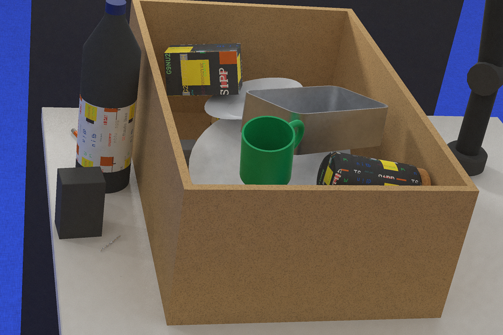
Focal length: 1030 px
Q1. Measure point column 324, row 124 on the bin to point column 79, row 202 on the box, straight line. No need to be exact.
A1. about 0.4m

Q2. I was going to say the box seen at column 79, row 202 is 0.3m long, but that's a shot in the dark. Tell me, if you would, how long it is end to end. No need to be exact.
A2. about 0.1m

